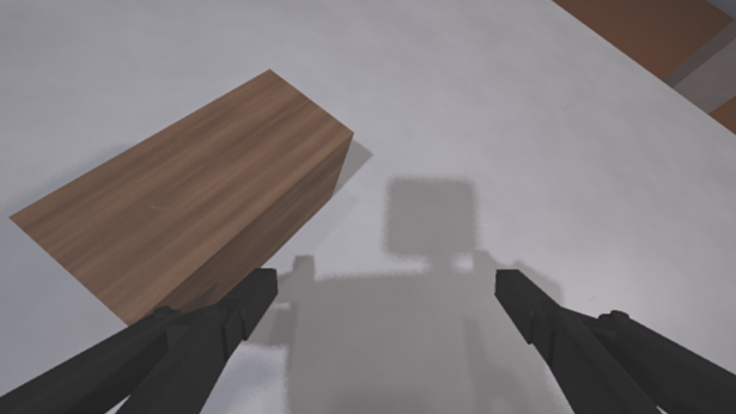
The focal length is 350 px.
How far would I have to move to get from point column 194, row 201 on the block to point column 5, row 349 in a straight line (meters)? 0.11 m
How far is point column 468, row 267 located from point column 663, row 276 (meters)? 0.17 m
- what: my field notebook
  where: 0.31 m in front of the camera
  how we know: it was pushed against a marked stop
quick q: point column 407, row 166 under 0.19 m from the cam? no
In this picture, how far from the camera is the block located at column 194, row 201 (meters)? 0.13 m
